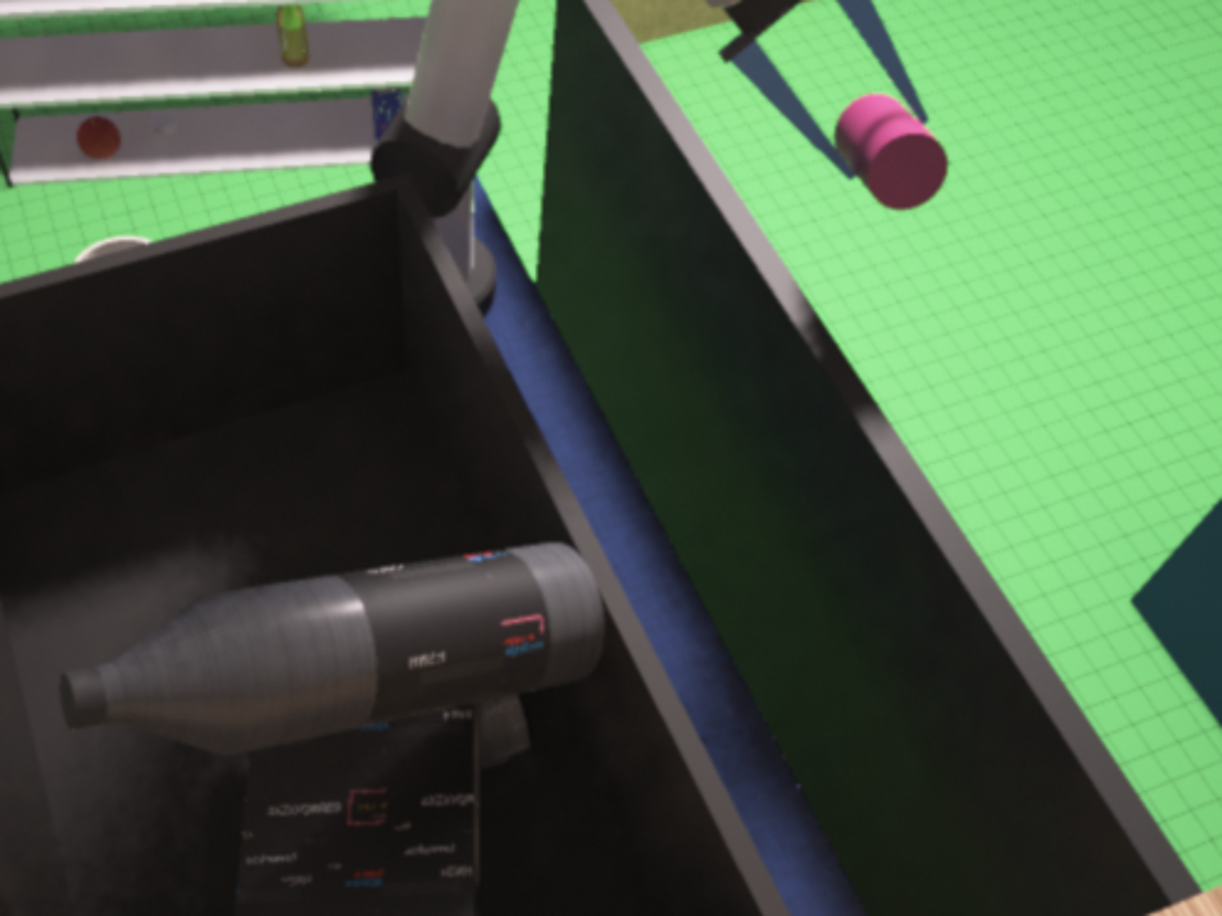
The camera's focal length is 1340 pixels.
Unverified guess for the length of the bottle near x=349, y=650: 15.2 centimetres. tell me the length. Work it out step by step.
Distance ≈ 74.6 cm
Endpoints: (62, 708), (598, 593)
Apparent size = √((598 - 62)² + (708 - 593)²) = 548 px
Actual size = distance · apparent size / focal length = 74.6 · 548 / 1340 = 30.5 cm
